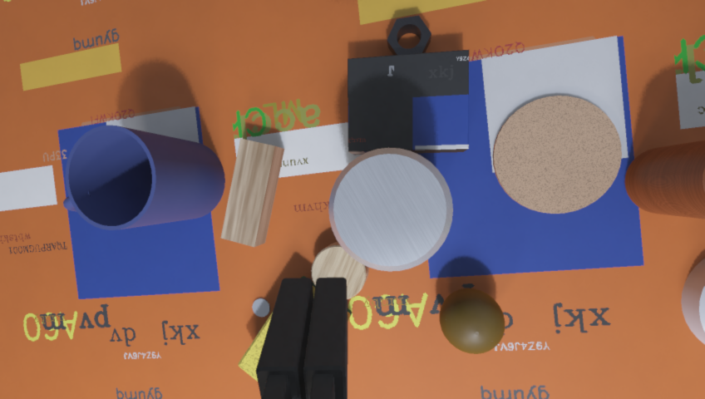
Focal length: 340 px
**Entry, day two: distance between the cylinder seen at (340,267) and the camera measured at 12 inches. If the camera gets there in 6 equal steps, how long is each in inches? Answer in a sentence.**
That comes to 2 inches.

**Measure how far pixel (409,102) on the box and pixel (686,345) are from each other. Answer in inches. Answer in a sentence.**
From pixel (409,102) on the box to pixel (686,345) it is 12 inches.

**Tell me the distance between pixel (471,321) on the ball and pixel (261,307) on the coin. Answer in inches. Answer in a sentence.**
The vector from pixel (471,321) on the ball to pixel (261,307) on the coin has a length of 8 inches.

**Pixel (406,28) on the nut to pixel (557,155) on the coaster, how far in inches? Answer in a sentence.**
The Euclidean distance from pixel (406,28) on the nut to pixel (557,155) on the coaster measures 6.7 inches.

